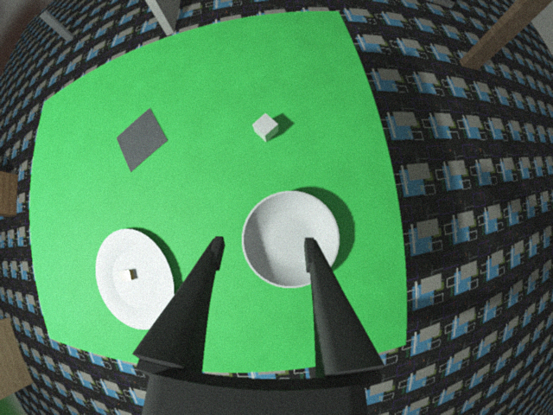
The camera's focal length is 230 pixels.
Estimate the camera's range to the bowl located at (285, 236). Approximately 38.2 cm.
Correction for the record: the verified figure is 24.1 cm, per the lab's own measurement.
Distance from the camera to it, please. That's 24.1 cm.
